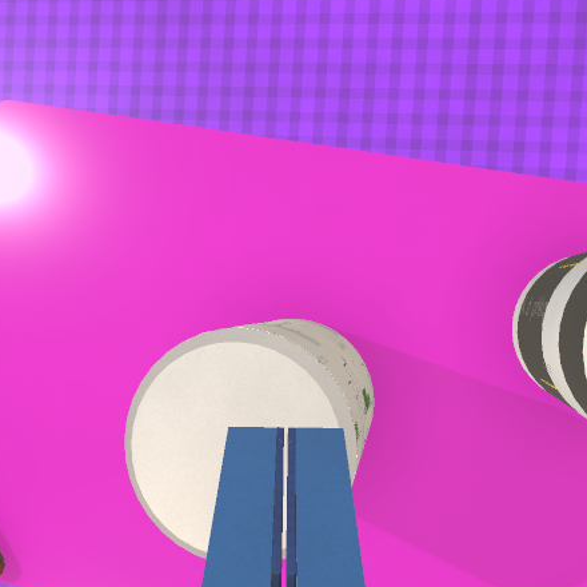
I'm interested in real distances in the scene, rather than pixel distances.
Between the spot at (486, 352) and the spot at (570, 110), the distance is 11.1 cm.
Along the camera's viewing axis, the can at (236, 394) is 20.3 cm out.
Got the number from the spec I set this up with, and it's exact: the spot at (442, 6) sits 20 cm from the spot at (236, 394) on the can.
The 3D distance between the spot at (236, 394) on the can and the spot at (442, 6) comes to 20 cm.
